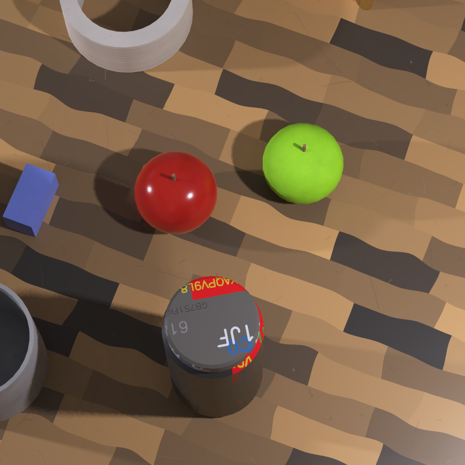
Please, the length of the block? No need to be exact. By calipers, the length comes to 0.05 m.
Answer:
0.05 m.
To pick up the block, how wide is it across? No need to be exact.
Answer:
0.03 m.
